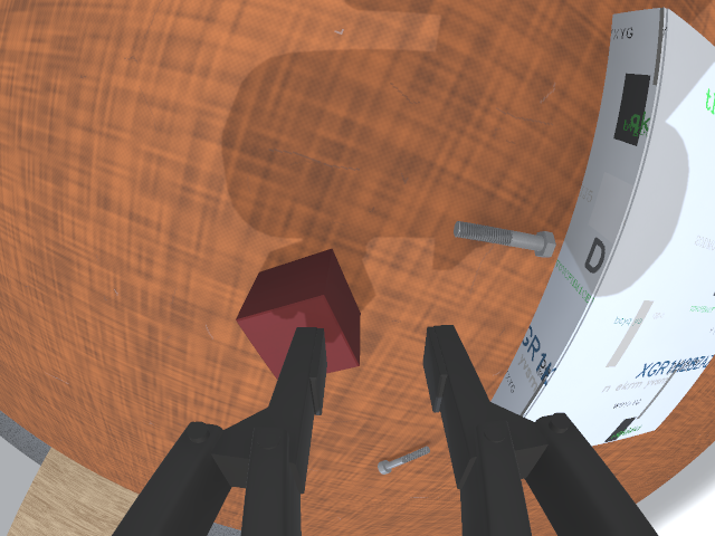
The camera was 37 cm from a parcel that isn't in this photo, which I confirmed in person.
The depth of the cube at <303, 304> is 9.8 cm.
